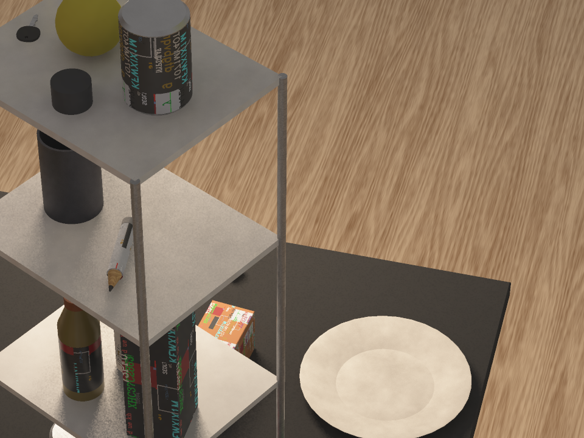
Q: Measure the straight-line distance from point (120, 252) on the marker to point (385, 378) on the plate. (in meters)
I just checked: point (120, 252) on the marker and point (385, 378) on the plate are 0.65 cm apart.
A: About 0.65 m, going by the photo. Is 0.65 cm a typo?
